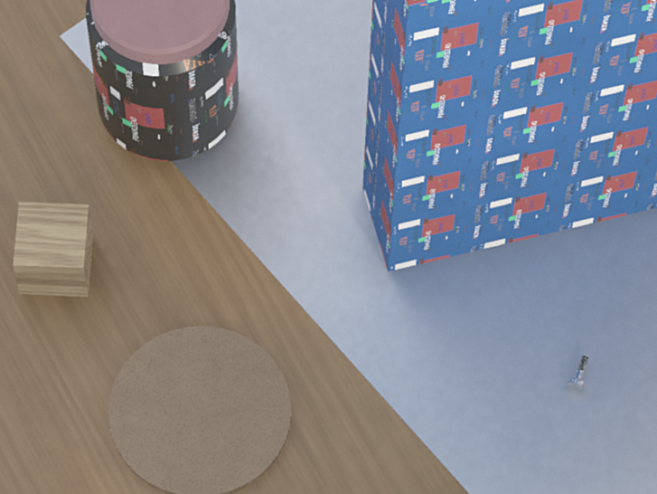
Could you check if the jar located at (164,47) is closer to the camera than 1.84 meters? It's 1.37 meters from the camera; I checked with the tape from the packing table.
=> Yes.
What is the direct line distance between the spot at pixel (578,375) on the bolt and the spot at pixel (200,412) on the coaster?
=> About 0.2 meters.
